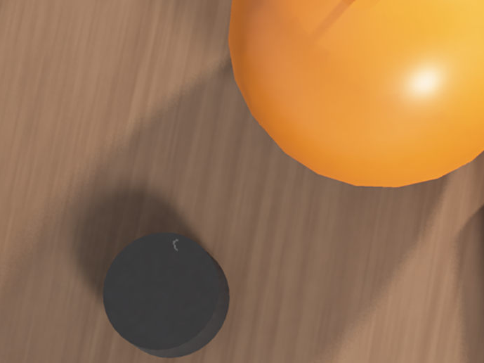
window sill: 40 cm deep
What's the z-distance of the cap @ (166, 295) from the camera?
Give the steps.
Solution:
Real size ≈ 3.4 cm
Edge pixels: (121, 251), (210, 340)
Size in pixels = √((210 - 121)² + (340 - 251)²) = 126 px
Focal length ≈ 2350 px
Depth = focal length · real size / size in pixels = 2350 · 3.4 / 126 = 63.4 cm
